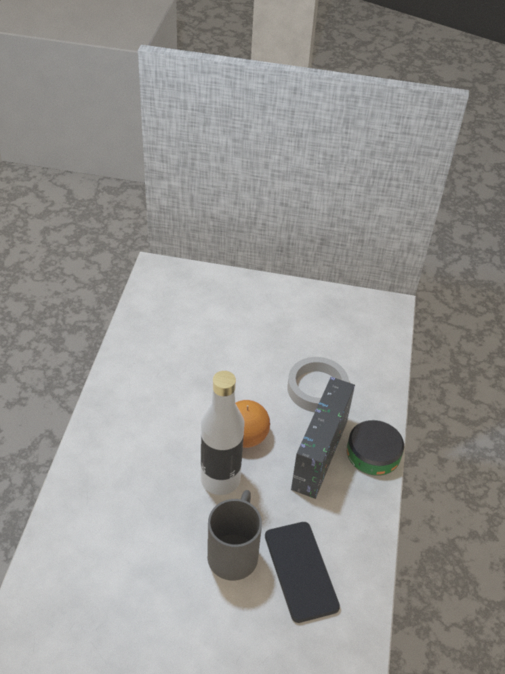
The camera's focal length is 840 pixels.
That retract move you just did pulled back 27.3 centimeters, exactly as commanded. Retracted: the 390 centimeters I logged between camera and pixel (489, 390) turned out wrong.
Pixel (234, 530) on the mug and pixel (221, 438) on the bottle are 14.4 centimeters apart.
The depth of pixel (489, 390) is 247.8 centimeters.
